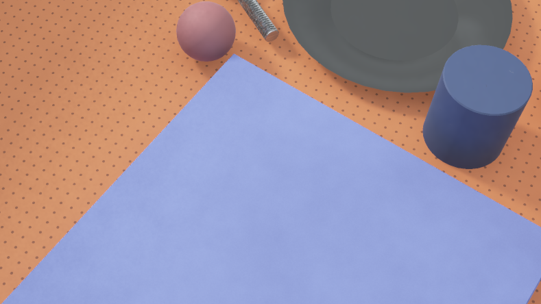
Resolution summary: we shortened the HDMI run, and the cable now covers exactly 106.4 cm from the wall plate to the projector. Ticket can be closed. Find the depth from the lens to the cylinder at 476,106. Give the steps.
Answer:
True size ≈ 5.4 cm
Opposite edges: (437, 87), (514, 126)
Apparent size = √((514 − 437)² + (126 − 87)²) = 86 px
Focal length ≈ 800 px
Depth = focal length × true size / apparent size = 800 × 5.4 / 86 = 50.2 cm
